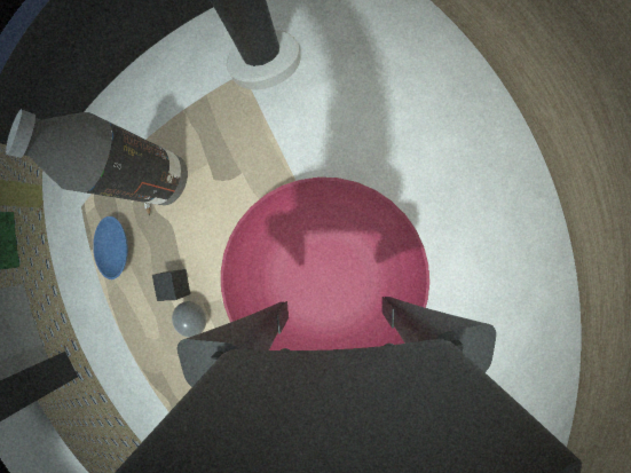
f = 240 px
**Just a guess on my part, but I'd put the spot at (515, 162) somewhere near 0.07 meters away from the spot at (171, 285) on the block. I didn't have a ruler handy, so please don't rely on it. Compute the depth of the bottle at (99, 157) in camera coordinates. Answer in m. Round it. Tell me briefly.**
0.12 meters or so.

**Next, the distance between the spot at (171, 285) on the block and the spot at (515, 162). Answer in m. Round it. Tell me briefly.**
Close to 0.43 meters.

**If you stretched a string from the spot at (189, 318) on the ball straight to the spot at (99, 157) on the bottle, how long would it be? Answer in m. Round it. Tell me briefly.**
approx 0.17 meters

